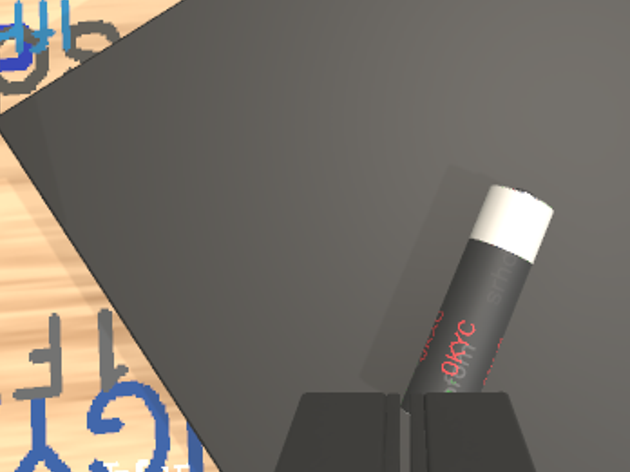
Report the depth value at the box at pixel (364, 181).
17.9cm.
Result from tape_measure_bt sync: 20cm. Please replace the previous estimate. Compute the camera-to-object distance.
20cm.
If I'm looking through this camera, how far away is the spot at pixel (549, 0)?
20cm.
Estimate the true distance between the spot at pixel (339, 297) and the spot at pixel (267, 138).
4.3cm.
